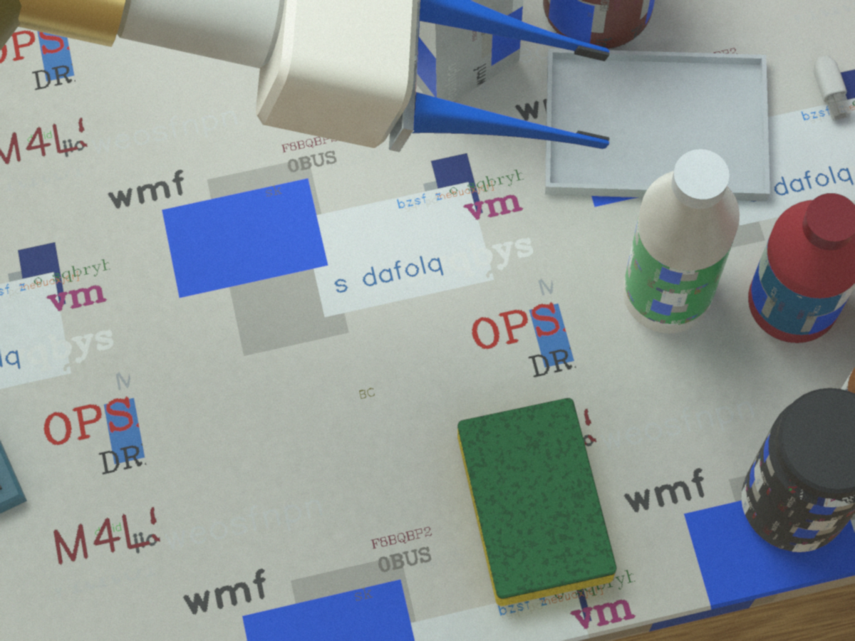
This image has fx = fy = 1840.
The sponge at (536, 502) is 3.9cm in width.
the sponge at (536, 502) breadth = 3.9cm.
